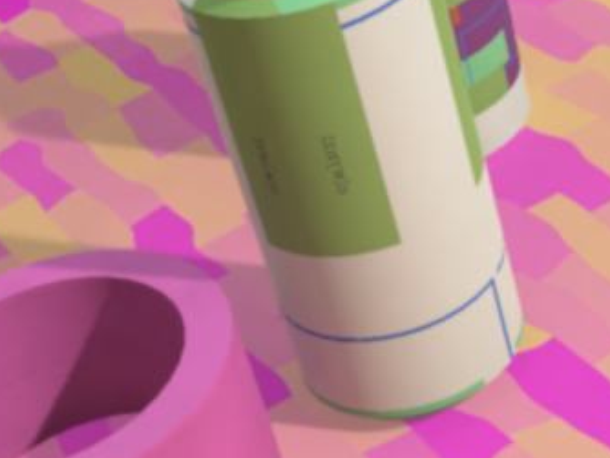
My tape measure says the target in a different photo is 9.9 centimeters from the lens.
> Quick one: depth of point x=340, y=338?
The distance from the camera to point x=340, y=338 is 48.2 centimeters.
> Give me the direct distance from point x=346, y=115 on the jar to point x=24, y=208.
As the crow flies, point x=346, y=115 on the jar to point x=24, y=208 is 22.4 centimeters.
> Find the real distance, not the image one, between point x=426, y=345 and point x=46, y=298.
The vector from point x=426, y=345 to point x=46, y=298 has a length of 10.5 centimeters.
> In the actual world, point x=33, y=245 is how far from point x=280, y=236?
As the crow flies, point x=33, y=245 to point x=280, y=236 is 16.9 centimeters.
